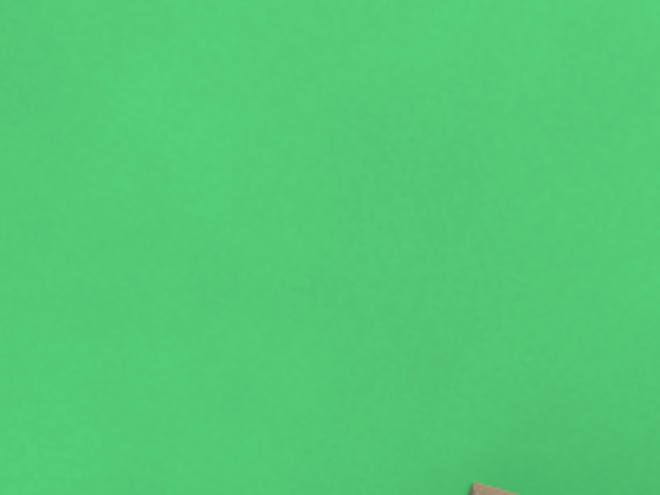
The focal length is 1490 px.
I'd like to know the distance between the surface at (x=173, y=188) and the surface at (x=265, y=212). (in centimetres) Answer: 0.9 cm
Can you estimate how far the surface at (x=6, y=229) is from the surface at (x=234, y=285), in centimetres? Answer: 2.2 cm
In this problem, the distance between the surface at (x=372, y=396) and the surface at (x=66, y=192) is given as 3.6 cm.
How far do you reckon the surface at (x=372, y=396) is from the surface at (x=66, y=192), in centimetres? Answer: 3.6 cm
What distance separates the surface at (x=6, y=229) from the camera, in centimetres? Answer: 14.7 cm
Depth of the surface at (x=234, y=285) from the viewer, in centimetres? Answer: 14.8 cm
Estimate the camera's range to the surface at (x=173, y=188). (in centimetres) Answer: 14.5 cm
